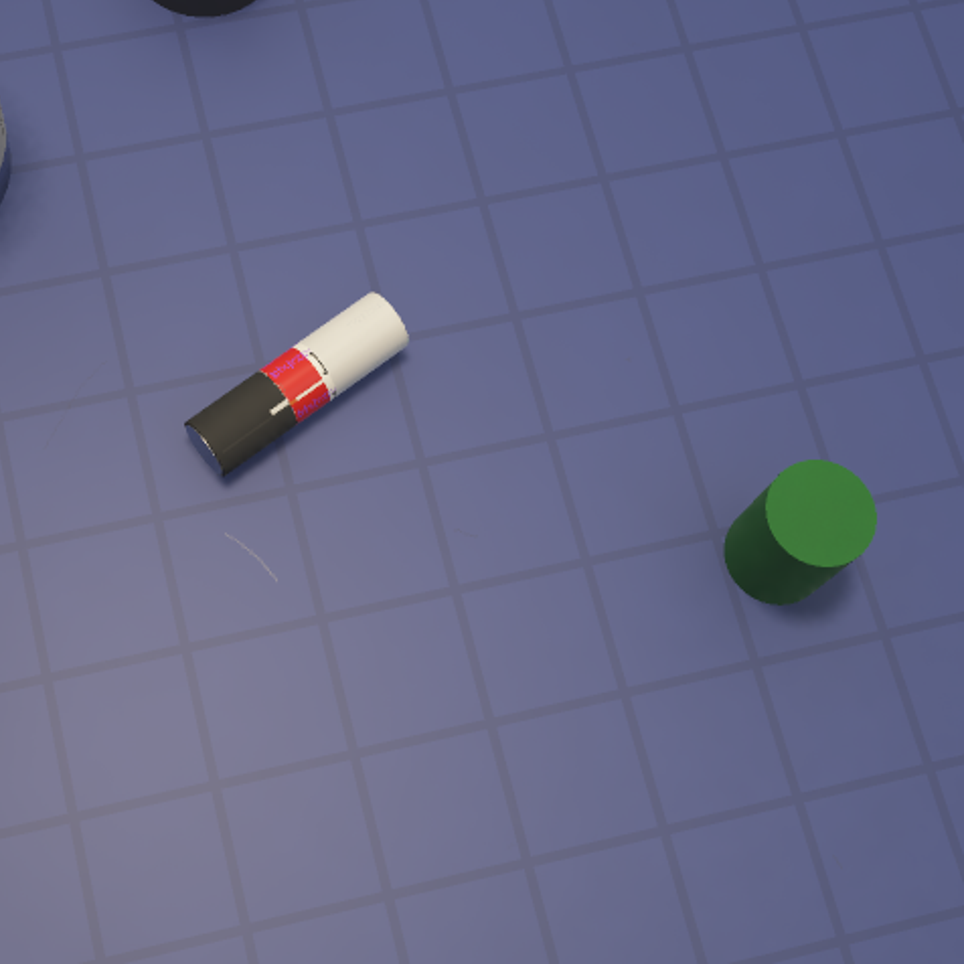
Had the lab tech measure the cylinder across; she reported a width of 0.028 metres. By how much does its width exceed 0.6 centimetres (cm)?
2.2 centimetres

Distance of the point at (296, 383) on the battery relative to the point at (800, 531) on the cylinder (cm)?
13.9 centimetres

